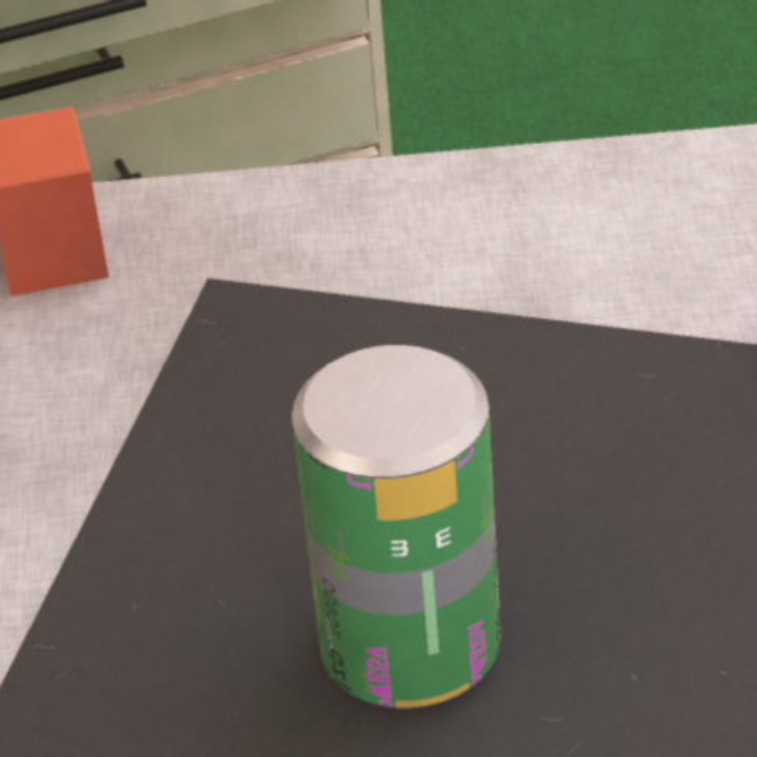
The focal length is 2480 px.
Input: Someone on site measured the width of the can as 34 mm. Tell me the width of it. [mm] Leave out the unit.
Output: 34
